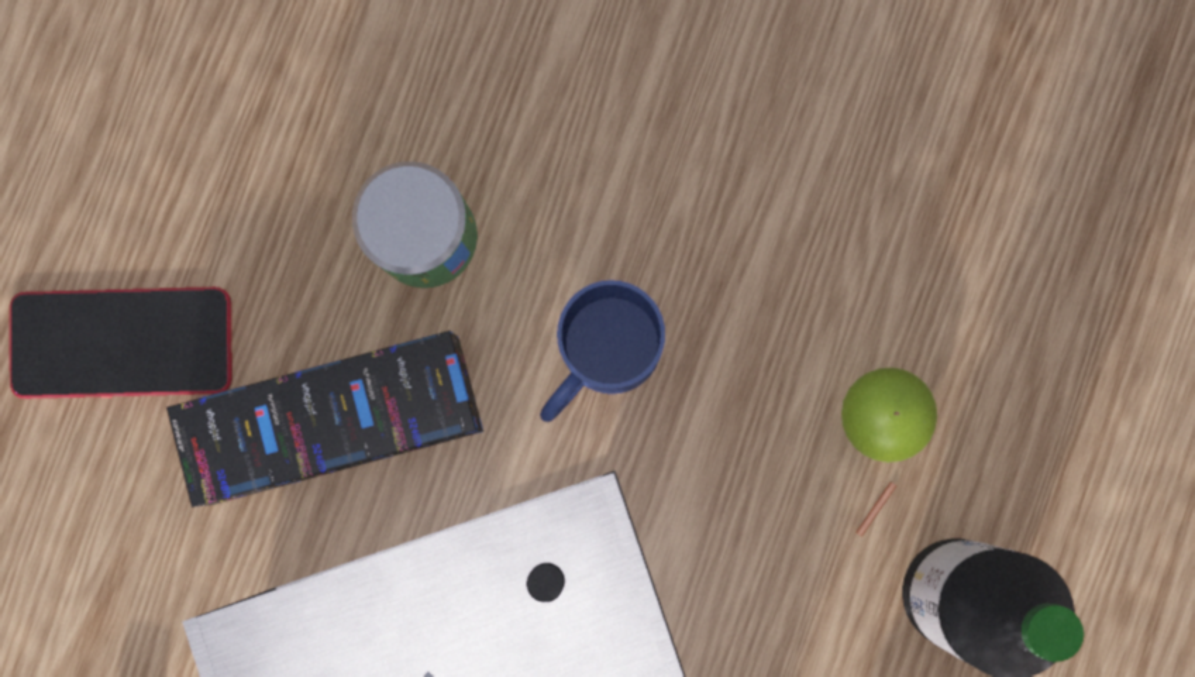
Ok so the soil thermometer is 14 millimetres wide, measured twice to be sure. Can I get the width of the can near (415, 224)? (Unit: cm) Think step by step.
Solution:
Depth ≈ 121.4 cm
Edges: (376, 263), (454, 186)
Span in the image = sqrt((454 - 376)^2 + (263 - 186)^2) = 110 px
Focal length ≈ 1870 px
Real span = depth * span in the image / focal length = 121.4 * 110 / 1870 = 7.1 cm
